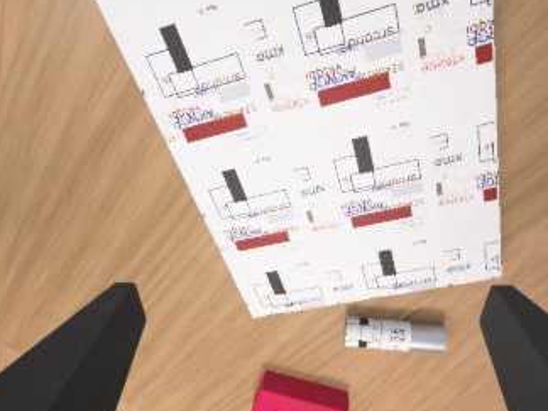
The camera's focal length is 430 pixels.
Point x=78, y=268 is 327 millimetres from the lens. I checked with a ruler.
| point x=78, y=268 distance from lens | 327 millimetres |
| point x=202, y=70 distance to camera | 232 millimetres |
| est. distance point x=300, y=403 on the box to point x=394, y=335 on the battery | 108 millimetres |
